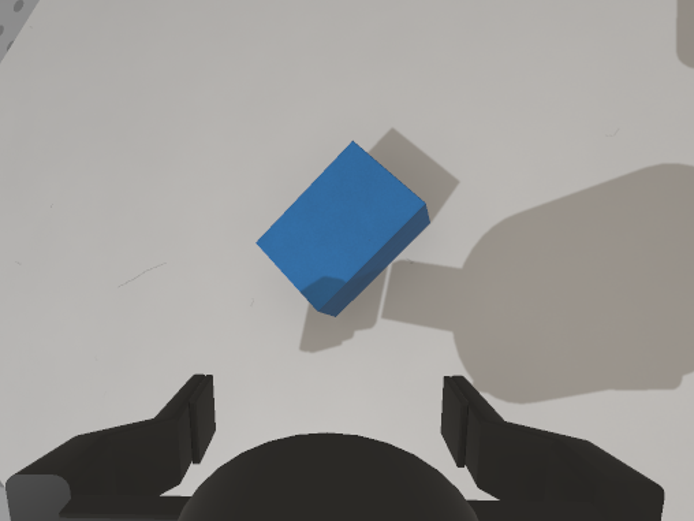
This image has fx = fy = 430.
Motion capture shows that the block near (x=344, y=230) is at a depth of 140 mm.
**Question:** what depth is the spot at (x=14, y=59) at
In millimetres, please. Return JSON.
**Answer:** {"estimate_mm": 236}

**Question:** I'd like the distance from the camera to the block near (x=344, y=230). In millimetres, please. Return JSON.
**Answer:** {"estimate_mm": 140}

